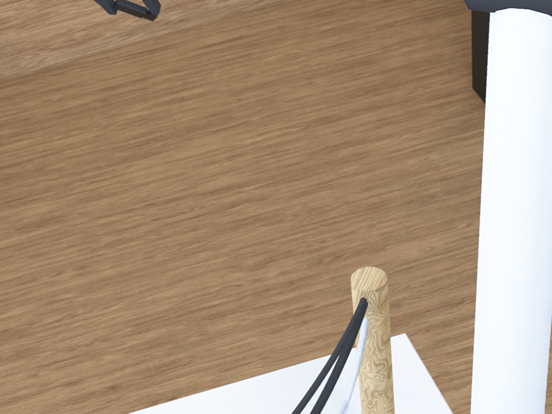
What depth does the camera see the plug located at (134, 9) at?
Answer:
1.443 metres
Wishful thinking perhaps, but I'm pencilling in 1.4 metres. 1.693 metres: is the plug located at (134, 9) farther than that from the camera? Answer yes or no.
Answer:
no
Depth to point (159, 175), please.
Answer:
3.109 metres
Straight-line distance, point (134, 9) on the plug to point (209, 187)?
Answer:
1.626 metres
